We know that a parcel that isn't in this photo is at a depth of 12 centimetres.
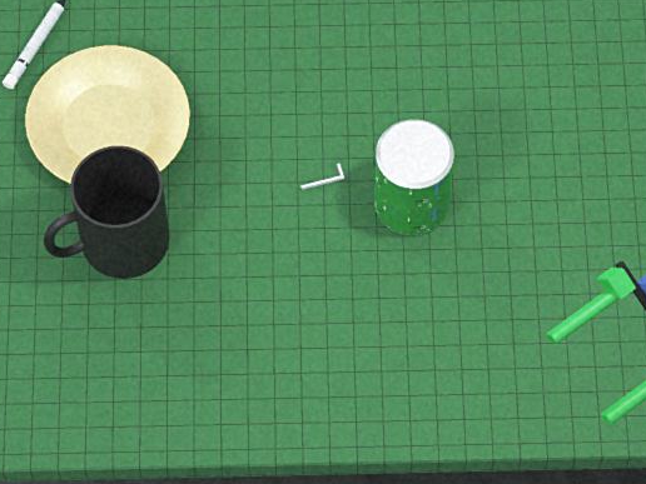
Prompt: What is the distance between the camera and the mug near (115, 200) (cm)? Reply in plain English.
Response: Roughly 251 centimetres.

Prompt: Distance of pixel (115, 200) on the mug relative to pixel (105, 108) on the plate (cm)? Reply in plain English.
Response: I'd say 11 centimetres.

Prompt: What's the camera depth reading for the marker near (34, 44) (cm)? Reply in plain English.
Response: Approximately 258 centimetres.

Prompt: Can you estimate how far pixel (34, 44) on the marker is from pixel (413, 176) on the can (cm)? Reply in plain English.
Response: My estimate is 44 centimetres.

